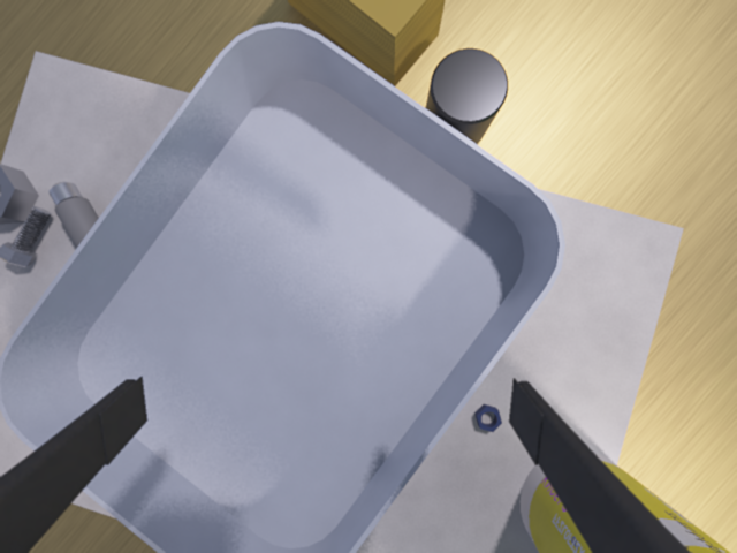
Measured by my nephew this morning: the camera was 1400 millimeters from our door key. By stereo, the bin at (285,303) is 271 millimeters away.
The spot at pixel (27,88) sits 288 millimeters from the camera.
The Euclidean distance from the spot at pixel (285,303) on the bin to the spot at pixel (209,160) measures 106 millimeters.
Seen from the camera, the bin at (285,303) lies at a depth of 271 millimeters.
